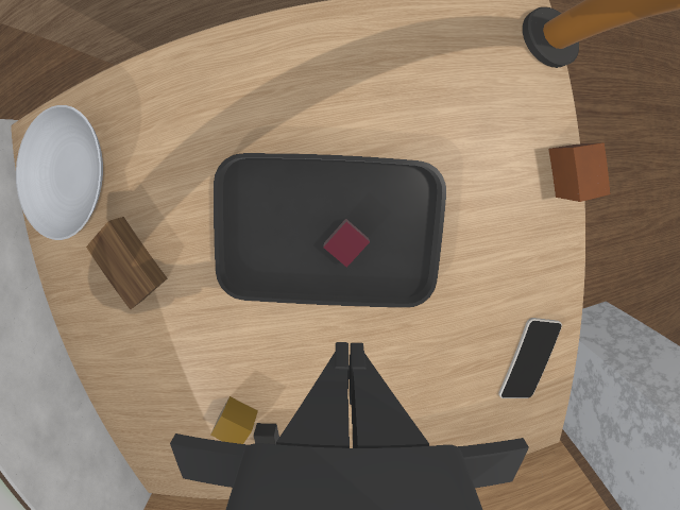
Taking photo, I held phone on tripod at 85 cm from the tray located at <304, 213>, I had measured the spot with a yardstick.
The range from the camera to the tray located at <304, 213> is 85 cm.
